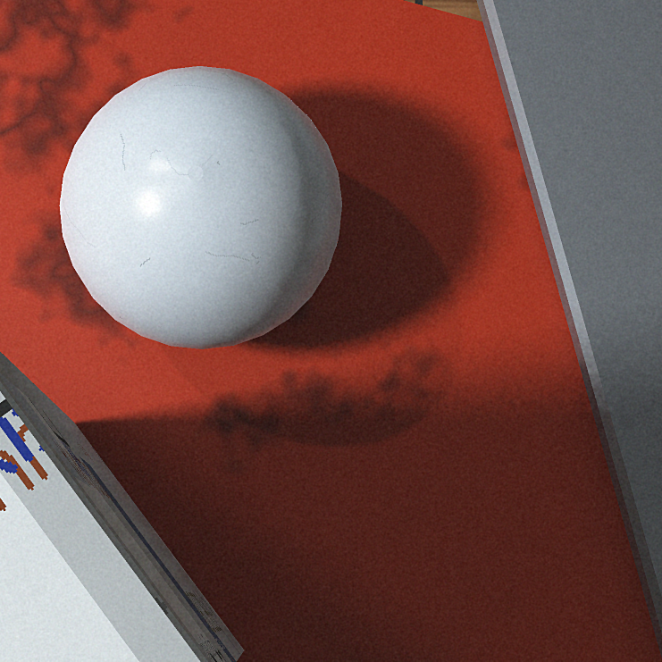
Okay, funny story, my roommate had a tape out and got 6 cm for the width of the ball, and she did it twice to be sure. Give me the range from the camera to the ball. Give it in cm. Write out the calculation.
Physical size ≈ 6.0 cm (as stated)
Edge pixels: (101, 108), (300, 307)
Size in the image = √((300 − 101)² + (307 − 108)²) = 281 px
Focal length ≈ 1730 px
Distance from the camera = focal length × physical size ÷ size in the image = 1730 × 6.0 ÷ 281 = 36.9 cm
